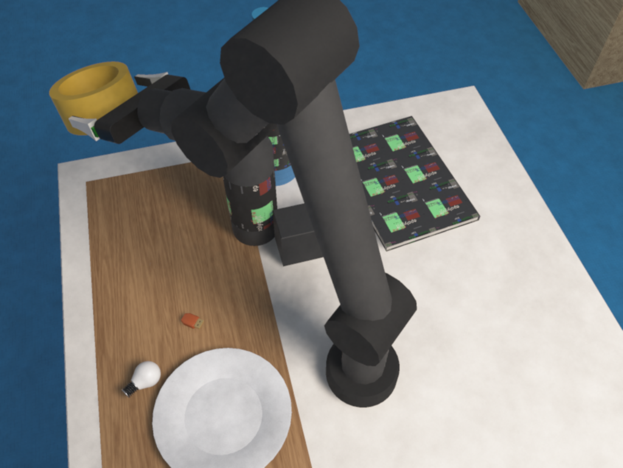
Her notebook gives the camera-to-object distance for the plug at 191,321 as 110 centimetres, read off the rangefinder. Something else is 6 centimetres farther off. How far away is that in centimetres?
116 centimetres
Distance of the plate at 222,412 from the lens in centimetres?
101.3 centimetres
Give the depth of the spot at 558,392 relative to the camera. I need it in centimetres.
103.9 centimetres
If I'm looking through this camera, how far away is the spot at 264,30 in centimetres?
54.7 centimetres
